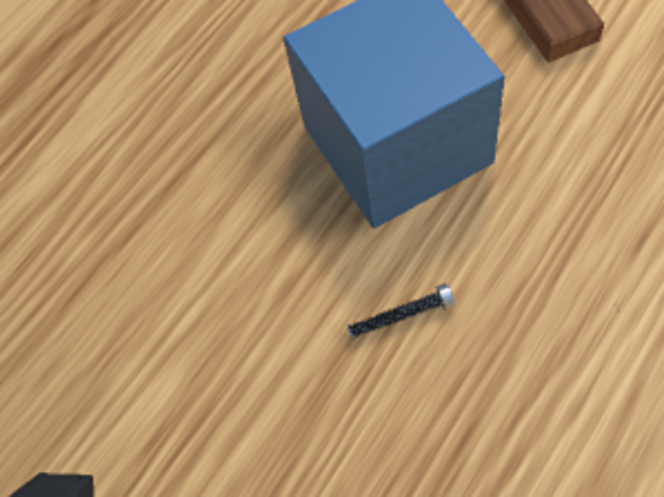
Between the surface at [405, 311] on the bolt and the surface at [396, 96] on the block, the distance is 6 centimetres.
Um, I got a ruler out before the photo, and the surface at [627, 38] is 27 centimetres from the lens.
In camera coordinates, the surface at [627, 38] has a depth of 27 centimetres.
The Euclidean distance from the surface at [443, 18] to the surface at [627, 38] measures 8 centimetres.
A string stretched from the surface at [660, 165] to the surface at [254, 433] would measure 14 centimetres.
